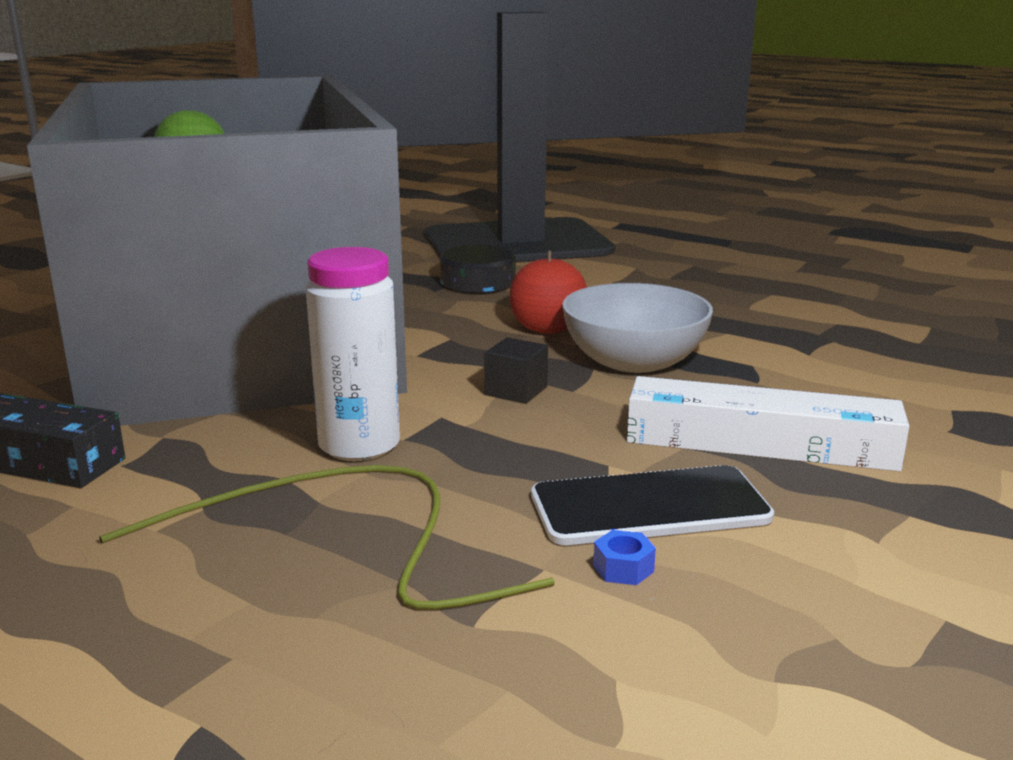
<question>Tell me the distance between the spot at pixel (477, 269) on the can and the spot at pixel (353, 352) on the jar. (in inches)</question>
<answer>15.9</answer>
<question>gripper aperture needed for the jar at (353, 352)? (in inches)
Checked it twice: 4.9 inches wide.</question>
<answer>4.9</answer>
